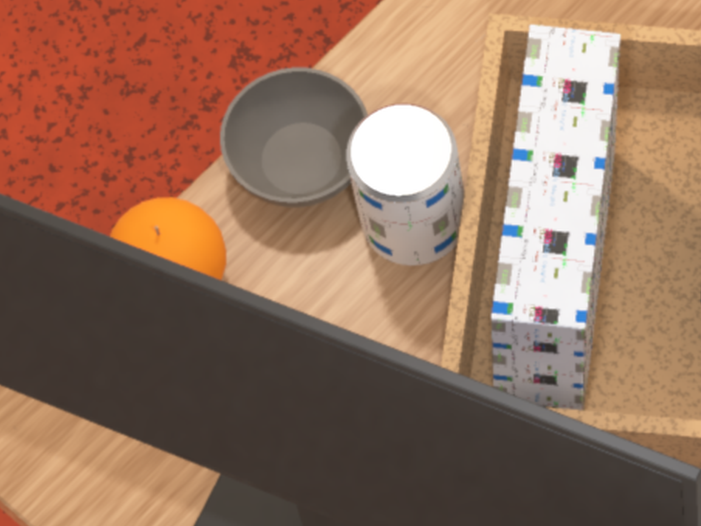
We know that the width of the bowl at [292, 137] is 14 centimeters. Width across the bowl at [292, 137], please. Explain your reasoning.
Actual size = 14.0 cm, as given
Answer: 14.0 cm
